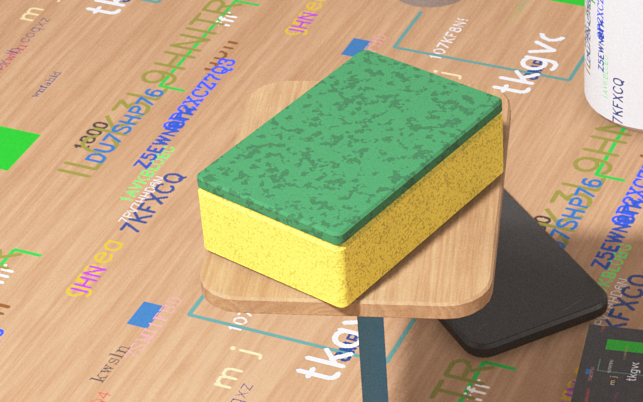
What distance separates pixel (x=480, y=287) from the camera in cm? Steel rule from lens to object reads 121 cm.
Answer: 121 cm.
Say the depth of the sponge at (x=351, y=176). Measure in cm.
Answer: 121.1 cm.
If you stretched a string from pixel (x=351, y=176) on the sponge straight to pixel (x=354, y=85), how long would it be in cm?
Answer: 8.6 cm.
